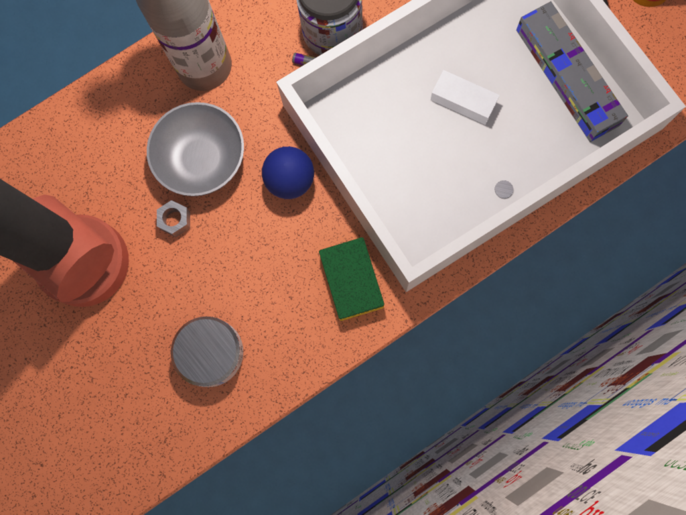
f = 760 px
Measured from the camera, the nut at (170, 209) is 0.982 m away.
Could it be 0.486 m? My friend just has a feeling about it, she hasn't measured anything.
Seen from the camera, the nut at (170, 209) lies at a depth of 0.982 m.
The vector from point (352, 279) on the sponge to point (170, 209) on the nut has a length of 0.253 m.
